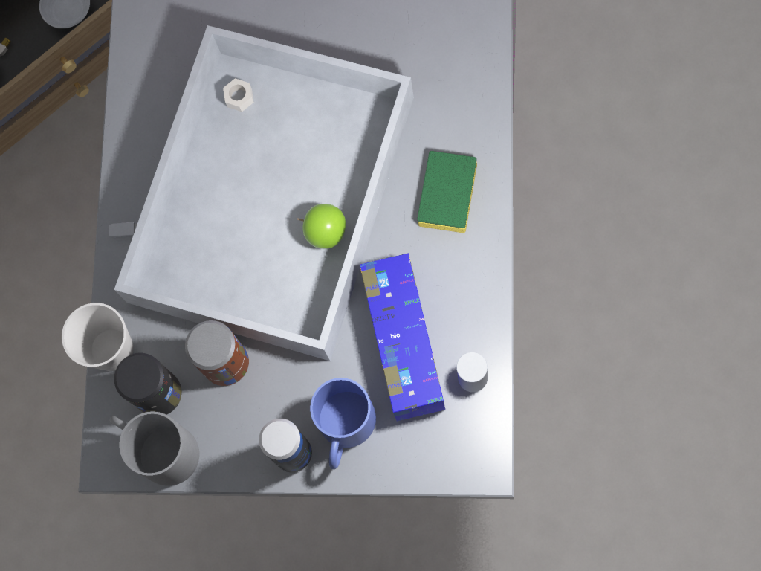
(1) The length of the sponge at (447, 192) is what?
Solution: about 0.11 meters
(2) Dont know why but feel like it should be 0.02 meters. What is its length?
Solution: about 0.11 meters
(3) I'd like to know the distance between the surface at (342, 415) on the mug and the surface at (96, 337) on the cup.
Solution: about 0.36 meters
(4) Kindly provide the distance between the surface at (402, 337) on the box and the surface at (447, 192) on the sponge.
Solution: about 0.23 meters
